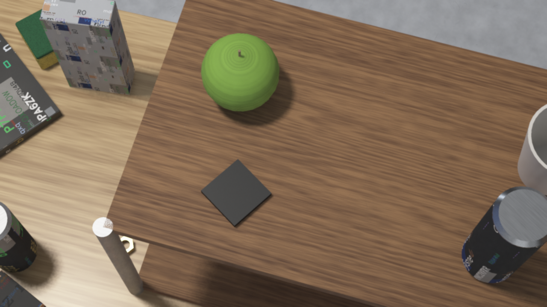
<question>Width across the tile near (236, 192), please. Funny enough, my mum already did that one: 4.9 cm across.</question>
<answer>4.9 cm</answer>
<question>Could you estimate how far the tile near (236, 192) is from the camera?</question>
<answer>~89.2 cm</answer>
